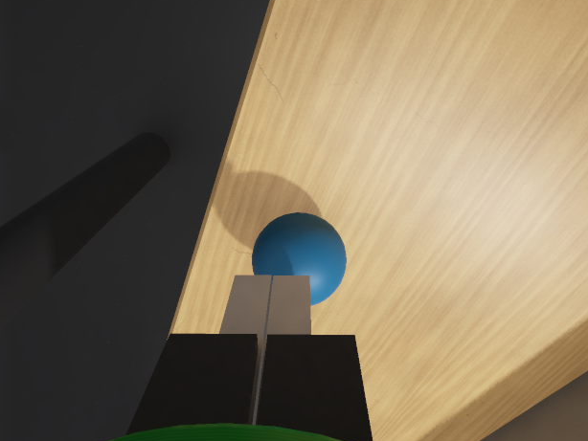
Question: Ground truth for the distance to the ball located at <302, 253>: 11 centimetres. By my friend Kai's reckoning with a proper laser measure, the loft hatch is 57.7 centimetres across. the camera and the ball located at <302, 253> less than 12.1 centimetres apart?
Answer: yes

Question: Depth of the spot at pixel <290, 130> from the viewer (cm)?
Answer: about 12.1 centimetres

